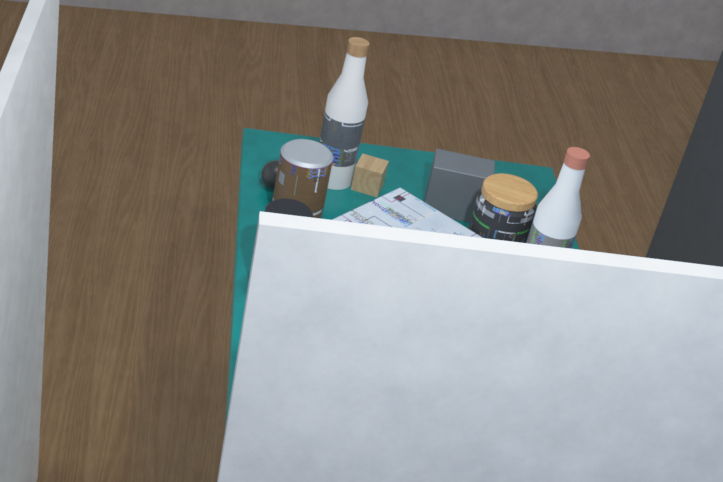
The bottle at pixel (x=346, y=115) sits 5.9 feet from the camera.
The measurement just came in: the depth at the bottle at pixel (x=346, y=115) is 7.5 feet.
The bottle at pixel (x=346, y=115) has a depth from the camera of 7.5 feet.
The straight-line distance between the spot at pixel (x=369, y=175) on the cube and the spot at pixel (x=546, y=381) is 3 feet.
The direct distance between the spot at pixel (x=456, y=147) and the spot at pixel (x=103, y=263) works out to 5.2 feet.
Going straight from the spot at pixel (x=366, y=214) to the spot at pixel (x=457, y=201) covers 0.8 feet.
